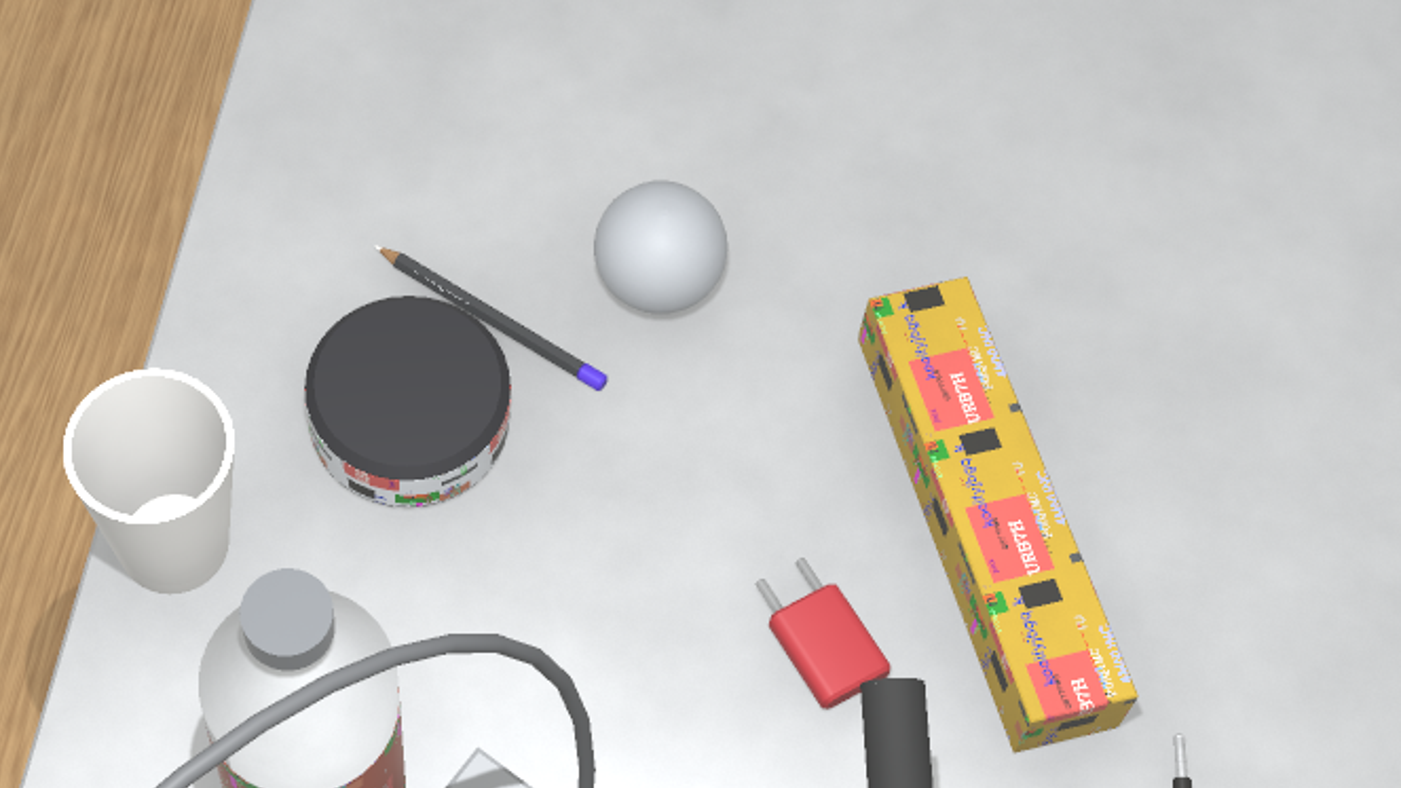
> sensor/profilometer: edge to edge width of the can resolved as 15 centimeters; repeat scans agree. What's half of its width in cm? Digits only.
7.5
